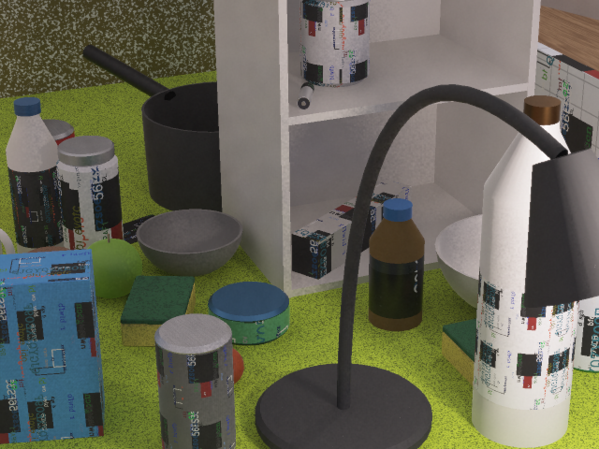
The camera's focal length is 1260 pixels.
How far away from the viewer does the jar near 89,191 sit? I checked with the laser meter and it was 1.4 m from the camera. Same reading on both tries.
You said it's 1.4 m.
